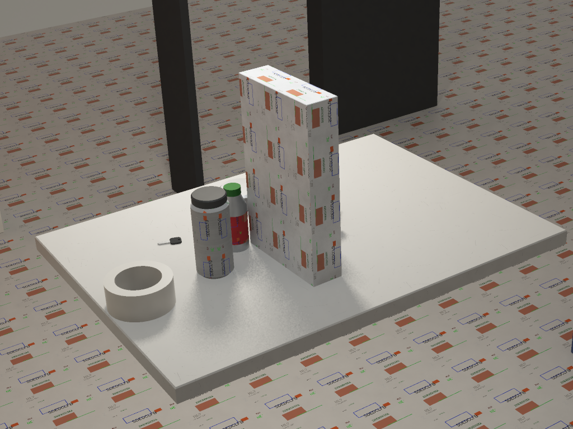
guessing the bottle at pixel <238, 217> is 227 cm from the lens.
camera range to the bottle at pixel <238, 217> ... 174 cm
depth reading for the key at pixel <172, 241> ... 181 cm
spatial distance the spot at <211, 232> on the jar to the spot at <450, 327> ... 157 cm
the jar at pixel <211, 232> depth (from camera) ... 165 cm
